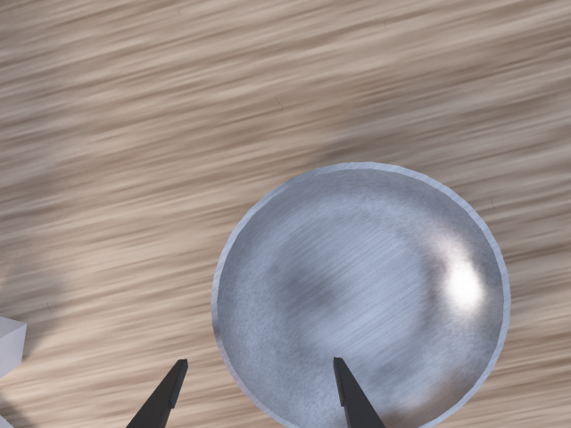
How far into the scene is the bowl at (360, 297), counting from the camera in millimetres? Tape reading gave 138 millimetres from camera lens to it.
138 millimetres

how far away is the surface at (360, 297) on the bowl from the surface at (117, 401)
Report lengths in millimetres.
125 millimetres

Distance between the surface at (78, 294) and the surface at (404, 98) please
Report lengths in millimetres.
165 millimetres

